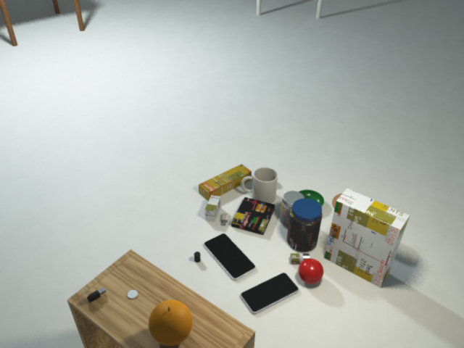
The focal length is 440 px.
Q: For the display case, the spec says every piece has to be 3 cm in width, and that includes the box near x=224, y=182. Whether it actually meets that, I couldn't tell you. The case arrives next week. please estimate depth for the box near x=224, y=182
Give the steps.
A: Physical span ≈ 5.9 cm
Edges: (221, 174), (229, 190)
Span in the image = √((229 - 221)² + (190 - 174)²) = 18 px
Depth = focal length · physical span / span in the image = 440 · 5.9 / 18 = 144.2 cm
